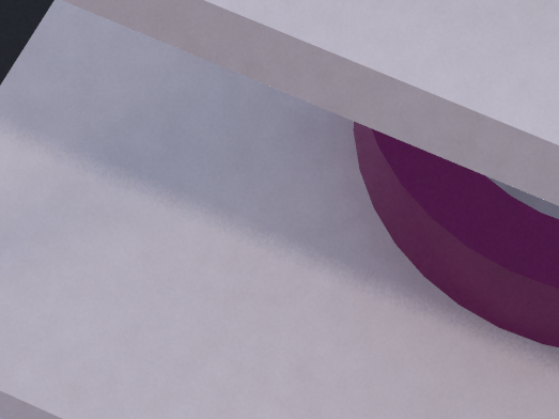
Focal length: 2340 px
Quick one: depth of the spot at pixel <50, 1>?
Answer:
68.9 centimeters
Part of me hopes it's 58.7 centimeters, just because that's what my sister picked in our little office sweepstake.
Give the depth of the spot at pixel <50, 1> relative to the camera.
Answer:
68.9 centimeters
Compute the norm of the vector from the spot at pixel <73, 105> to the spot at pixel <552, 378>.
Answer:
11.2 centimeters
